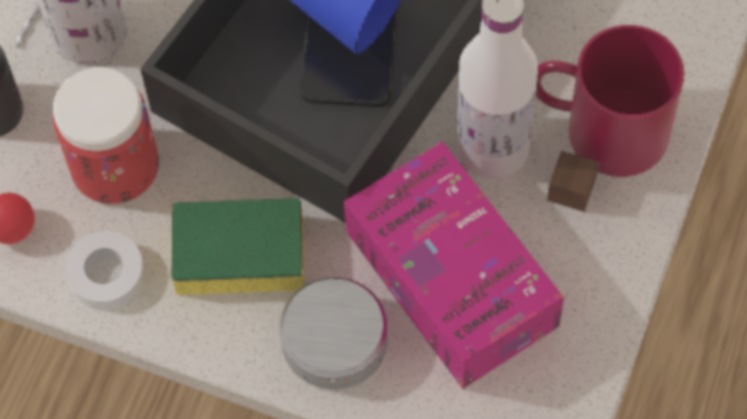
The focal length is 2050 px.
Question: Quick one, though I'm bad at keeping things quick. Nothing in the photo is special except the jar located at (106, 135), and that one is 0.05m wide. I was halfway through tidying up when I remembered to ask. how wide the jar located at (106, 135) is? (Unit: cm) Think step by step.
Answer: Physical size = 5.0 cm (given)
No estimate is needed, so the answer is 5.0 cm.
